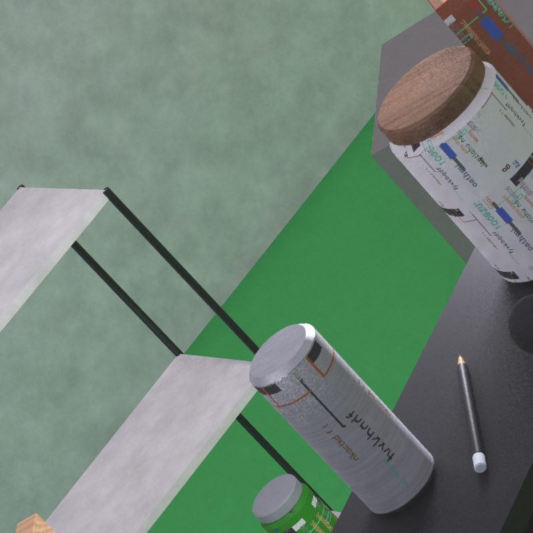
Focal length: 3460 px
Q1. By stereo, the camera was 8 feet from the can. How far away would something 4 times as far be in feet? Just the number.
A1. 32

